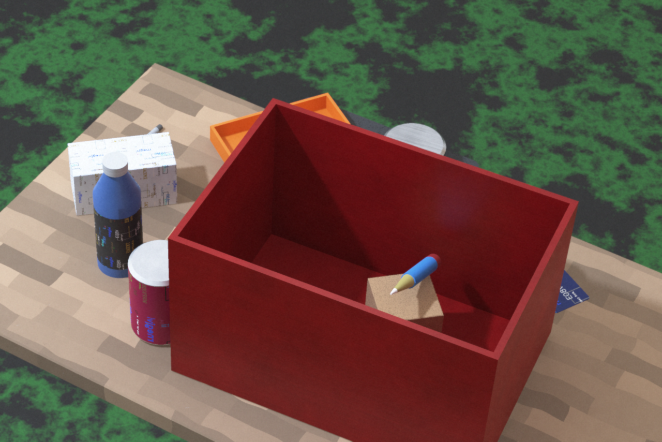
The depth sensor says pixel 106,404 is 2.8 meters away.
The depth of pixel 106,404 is 2.8 meters.
